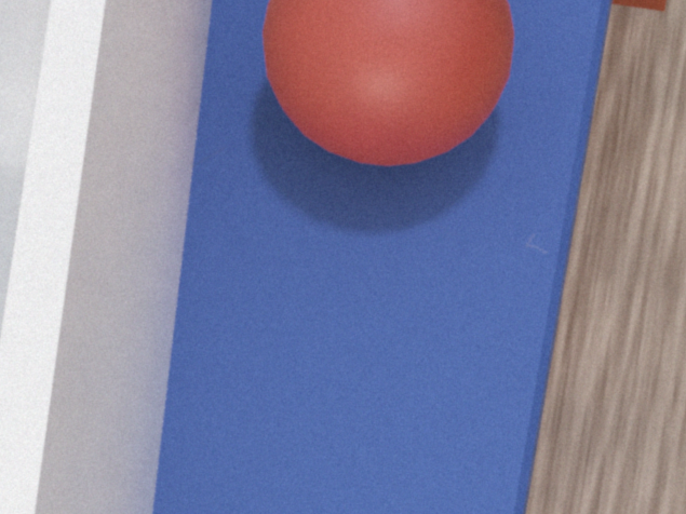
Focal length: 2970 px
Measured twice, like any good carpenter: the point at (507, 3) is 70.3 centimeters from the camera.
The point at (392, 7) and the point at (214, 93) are 7.1 centimeters apart.
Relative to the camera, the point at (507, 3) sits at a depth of 70.3 centimeters.
